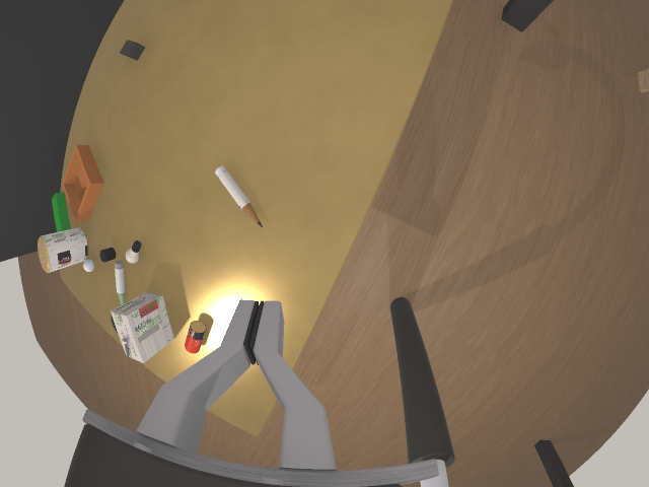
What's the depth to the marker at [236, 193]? 27.4 centimeters.
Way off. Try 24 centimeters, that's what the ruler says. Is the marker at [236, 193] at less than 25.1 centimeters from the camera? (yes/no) Yes.
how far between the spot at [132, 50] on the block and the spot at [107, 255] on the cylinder 31.7 centimeters.
